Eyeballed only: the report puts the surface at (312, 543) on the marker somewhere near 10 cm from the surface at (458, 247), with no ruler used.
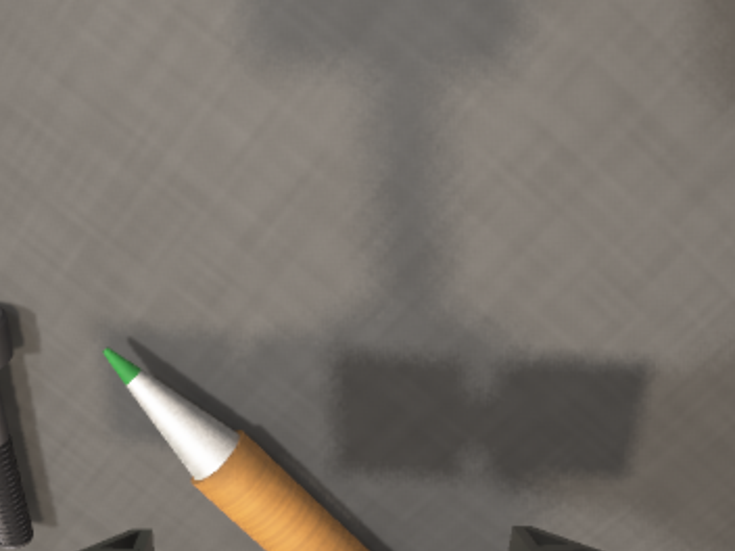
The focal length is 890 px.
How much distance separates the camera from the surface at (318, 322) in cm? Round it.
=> 21 cm
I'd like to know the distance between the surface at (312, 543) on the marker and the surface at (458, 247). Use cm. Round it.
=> 8 cm
